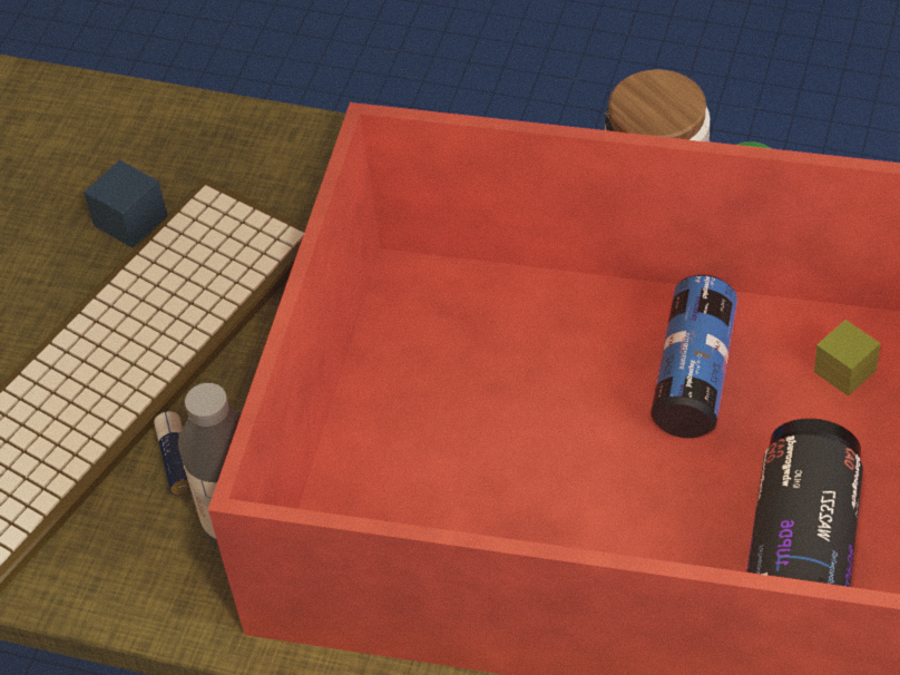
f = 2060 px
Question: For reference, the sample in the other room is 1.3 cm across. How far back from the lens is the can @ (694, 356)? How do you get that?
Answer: Actual span: about 5.2 cm
Endpoints: (663, 350), (727, 362)
Span in the image = sqrt((727 - 663)^2 + (362 - 350)^2) = 65 px
Distance = focal length * actual span / span in the image = 2060 * 5.2 / 65 = 164.8 cm
